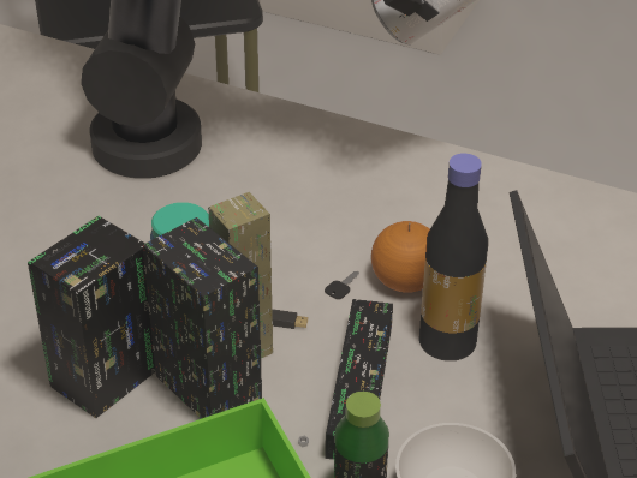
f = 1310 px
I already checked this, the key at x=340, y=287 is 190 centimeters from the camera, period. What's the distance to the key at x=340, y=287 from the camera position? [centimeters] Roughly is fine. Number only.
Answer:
190
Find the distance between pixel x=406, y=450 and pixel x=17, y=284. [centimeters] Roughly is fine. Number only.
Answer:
65
